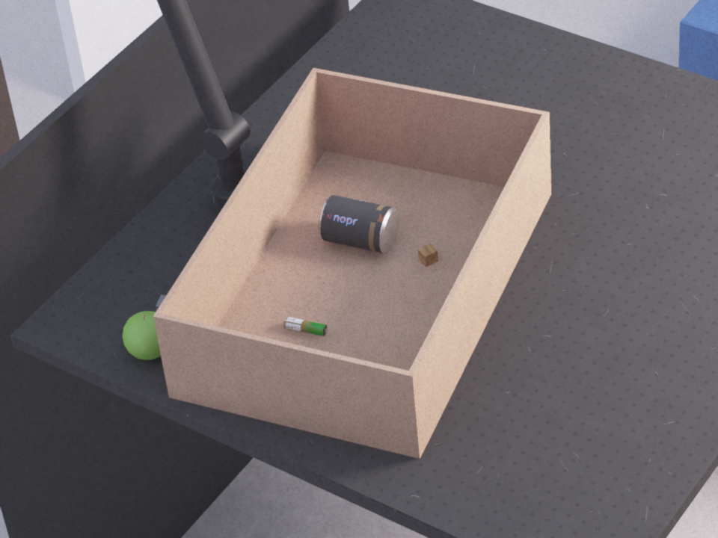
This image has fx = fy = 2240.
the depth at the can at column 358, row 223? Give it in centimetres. 349 cm.
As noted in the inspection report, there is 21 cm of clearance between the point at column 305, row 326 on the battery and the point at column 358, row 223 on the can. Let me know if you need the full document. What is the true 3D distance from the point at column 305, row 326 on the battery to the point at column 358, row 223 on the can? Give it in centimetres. 21 cm.
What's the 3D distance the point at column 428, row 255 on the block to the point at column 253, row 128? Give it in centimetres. 50 cm.
